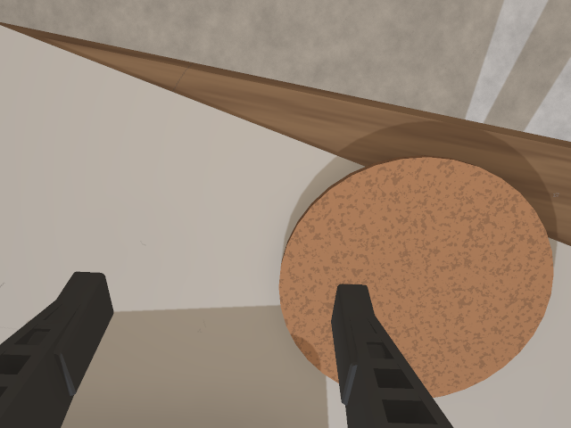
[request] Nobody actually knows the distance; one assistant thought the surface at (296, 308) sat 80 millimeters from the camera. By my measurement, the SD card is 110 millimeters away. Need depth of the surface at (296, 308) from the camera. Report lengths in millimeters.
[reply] 146
